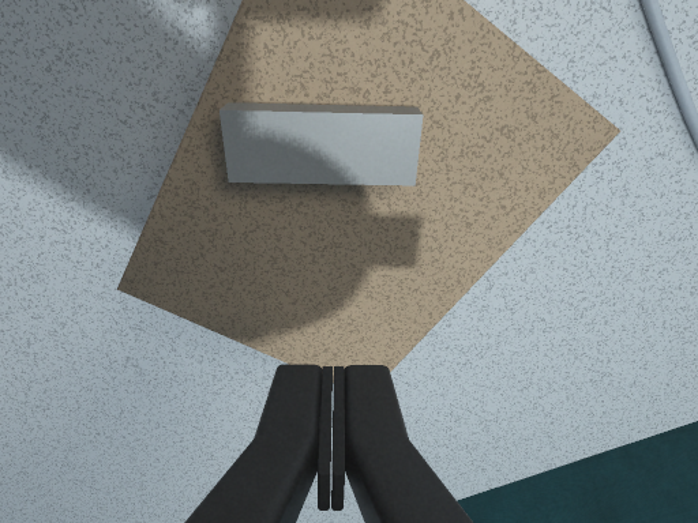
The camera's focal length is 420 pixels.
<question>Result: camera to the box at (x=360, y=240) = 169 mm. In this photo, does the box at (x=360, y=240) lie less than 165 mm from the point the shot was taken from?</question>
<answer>No</answer>
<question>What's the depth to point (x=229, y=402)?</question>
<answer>349 mm</answer>
